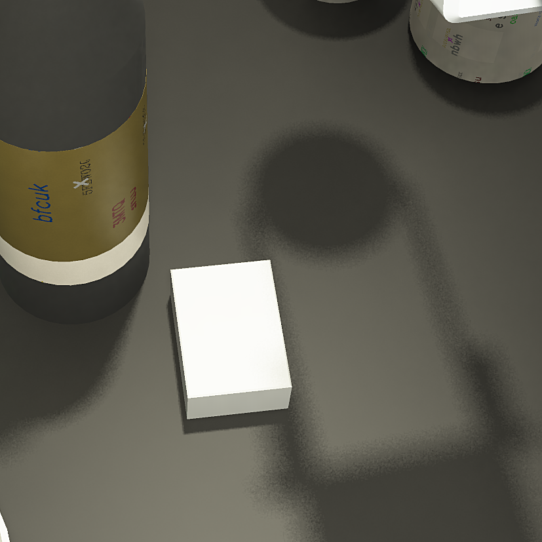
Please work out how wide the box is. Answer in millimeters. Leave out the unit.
49
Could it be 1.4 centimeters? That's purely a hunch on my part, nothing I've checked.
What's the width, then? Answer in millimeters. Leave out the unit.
49
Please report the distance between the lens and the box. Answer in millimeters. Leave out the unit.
675
